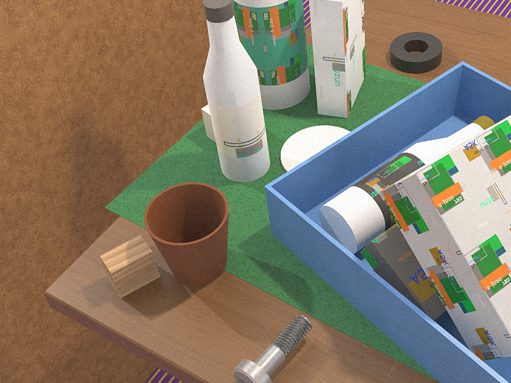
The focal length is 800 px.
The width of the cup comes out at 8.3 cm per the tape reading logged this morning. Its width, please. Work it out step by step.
Real span = 8.3 cm, as given
No estimate is needed, so the answer is 8.3 cm.
